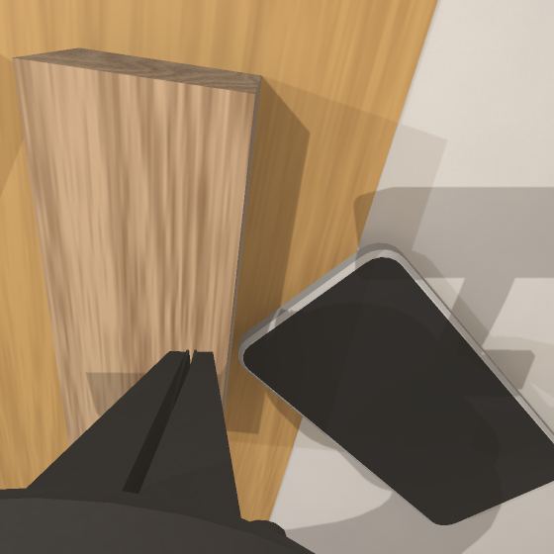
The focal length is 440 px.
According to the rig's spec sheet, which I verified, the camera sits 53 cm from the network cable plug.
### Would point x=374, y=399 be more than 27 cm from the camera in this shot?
No.

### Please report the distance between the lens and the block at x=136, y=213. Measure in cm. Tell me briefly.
Estimated at 10.8 cm.

